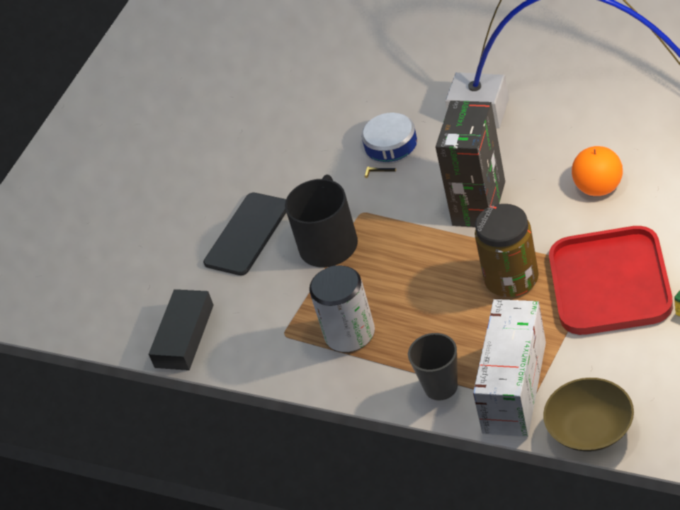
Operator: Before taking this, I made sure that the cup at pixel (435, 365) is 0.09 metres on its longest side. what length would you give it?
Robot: 0.09 metres
